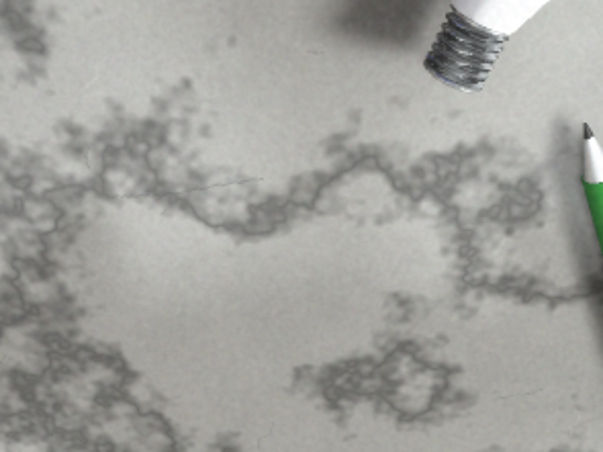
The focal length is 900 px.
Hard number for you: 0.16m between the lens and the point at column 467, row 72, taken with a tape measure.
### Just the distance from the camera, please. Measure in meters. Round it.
0.16m.

